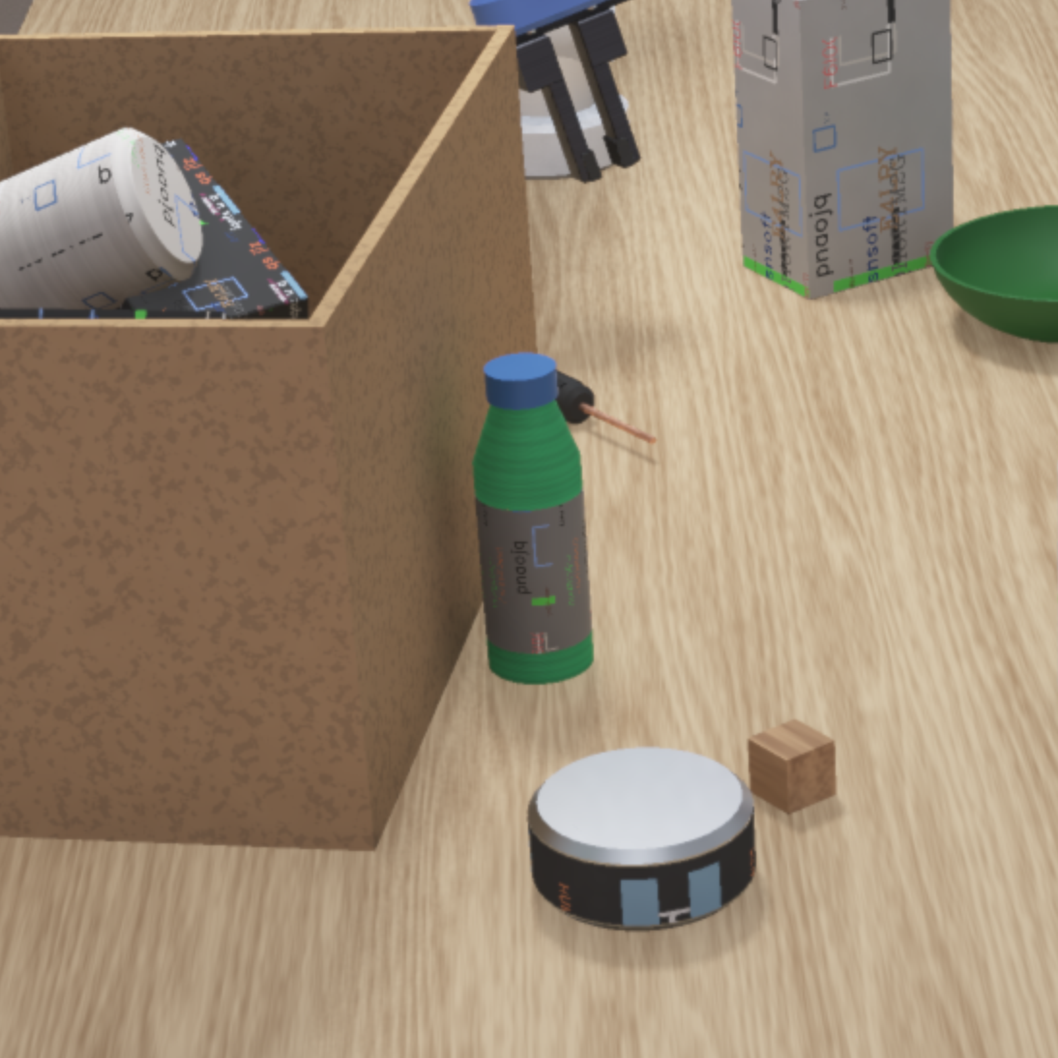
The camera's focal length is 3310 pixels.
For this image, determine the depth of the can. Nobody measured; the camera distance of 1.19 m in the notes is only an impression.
About 1.21 m.
